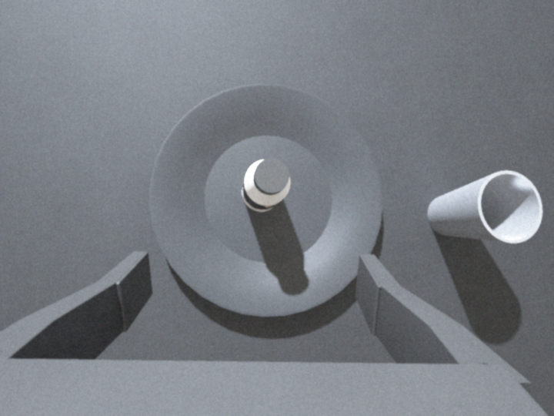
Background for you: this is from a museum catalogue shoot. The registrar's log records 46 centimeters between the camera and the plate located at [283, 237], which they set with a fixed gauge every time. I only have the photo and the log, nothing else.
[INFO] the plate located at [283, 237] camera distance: 46 centimeters.
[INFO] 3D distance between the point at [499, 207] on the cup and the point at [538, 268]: 16.9 centimeters.
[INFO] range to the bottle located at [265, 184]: 34.9 centimeters.
